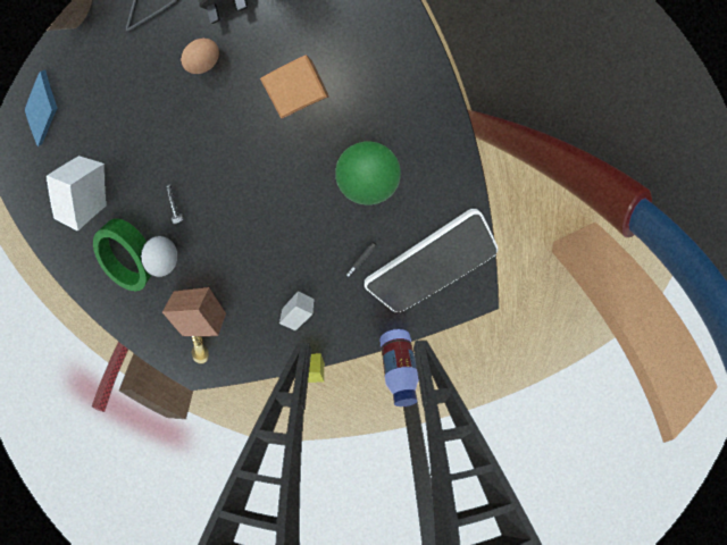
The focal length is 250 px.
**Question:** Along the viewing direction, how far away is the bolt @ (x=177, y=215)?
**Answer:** 0.191 metres

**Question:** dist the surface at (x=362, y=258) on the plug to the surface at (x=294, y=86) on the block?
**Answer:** 0.165 metres

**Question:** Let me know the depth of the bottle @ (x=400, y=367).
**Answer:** 0.293 metres

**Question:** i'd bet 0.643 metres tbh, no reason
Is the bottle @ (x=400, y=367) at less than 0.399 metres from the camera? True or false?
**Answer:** true

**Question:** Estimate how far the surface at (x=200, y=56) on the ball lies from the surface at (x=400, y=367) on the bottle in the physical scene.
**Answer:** 0.365 metres

